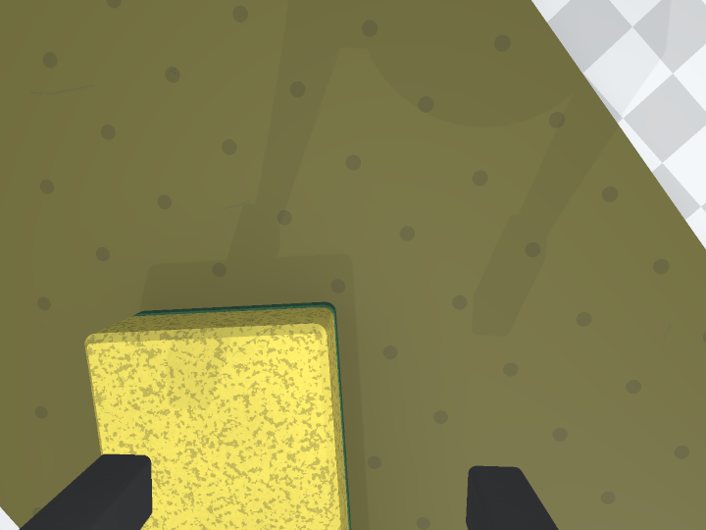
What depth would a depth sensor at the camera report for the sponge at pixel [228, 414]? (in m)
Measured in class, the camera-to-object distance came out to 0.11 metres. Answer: 0.11 metres
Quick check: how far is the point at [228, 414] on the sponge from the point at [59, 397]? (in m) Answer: about 0.071 metres
